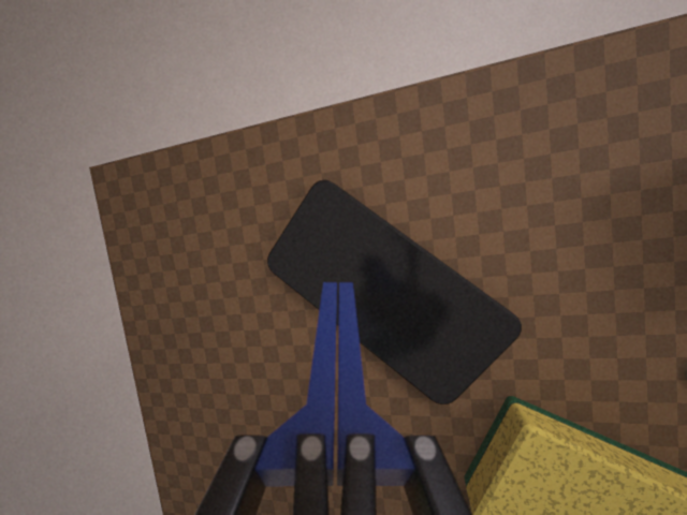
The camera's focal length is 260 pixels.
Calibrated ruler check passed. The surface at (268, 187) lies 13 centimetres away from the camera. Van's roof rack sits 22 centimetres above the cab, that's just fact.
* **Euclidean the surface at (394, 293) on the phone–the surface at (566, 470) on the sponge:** 9 centimetres
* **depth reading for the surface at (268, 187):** 13 centimetres
